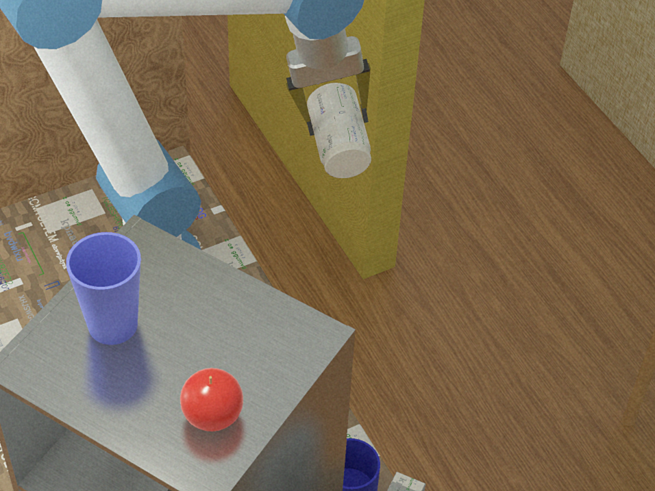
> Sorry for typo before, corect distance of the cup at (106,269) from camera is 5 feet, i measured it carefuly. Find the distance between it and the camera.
5 feet.
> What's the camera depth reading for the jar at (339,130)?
7.2 feet.
